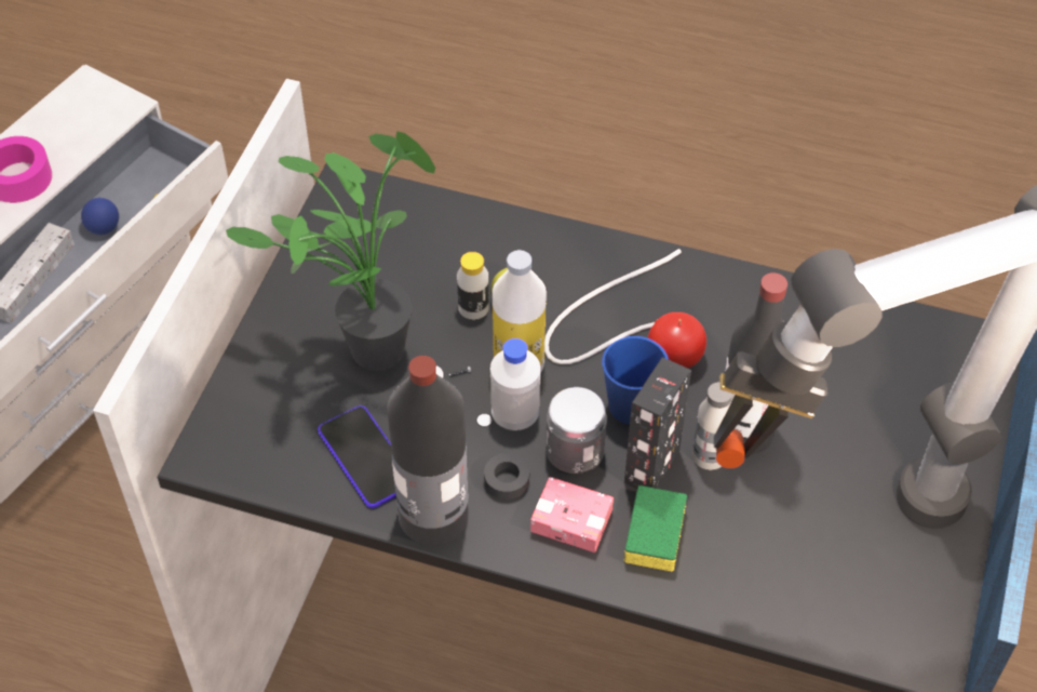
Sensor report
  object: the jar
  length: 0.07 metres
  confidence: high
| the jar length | 0.07 metres |
